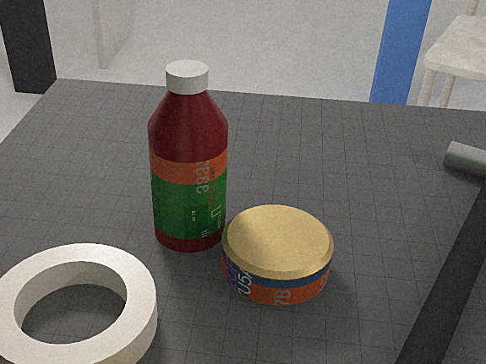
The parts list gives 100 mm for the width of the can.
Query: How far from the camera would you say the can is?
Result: The camera depth at the can is 495 mm.
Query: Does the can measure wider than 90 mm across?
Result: Yep.
